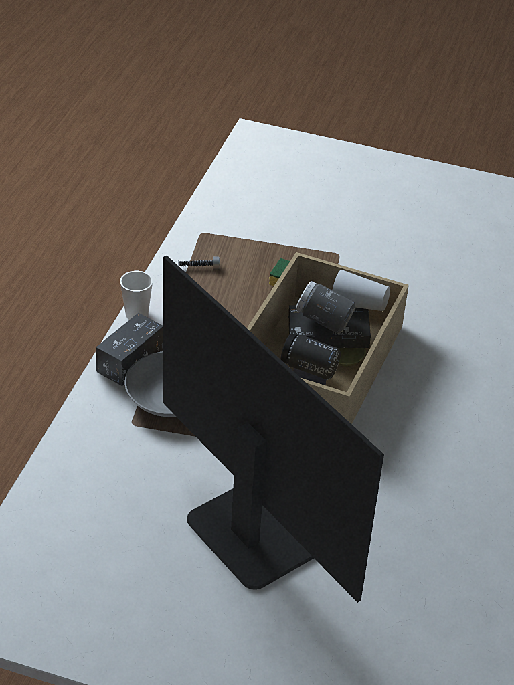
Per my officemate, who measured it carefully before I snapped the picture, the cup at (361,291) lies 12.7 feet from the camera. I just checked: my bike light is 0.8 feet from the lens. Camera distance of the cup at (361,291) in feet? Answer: 12.7 feet, as you mentioned.
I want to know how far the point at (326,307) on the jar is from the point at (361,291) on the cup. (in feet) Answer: 0.4 feet
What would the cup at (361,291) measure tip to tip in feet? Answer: 0.5 feet.
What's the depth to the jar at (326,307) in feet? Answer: It's 12.5 feet away.
